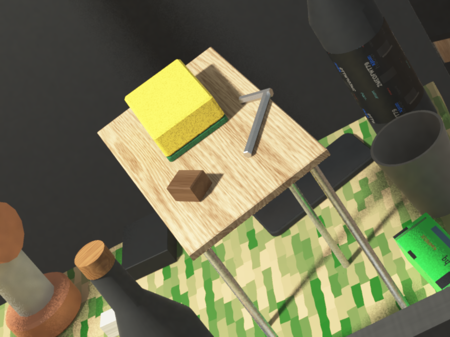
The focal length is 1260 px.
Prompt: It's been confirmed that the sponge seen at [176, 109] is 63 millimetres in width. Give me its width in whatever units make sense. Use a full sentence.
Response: The width across the sponge seen at [176, 109] works out to 63 millimetres.

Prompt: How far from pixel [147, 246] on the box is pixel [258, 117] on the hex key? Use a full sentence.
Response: As the crow flies, pixel [258, 117] on the hex key to pixel [147, 246] on the box is 501 millimetres.

